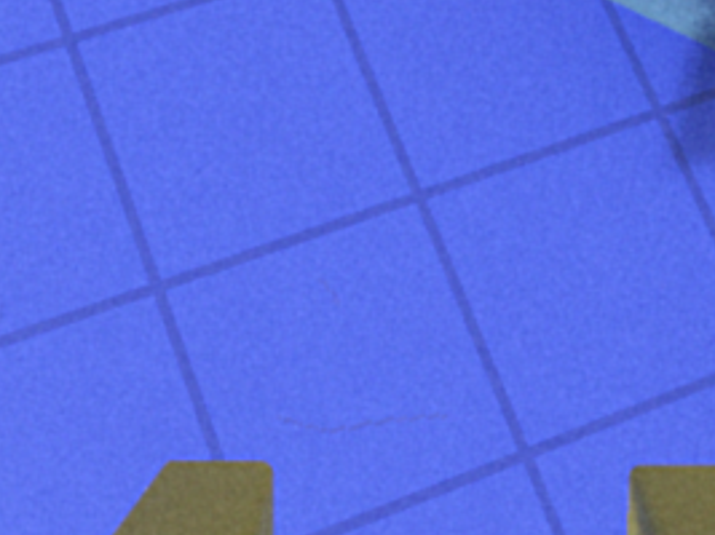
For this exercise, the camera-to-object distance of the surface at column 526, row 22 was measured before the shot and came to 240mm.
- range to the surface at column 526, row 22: 240mm
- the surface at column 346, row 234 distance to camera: 228mm
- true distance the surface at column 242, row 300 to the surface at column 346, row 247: 19mm
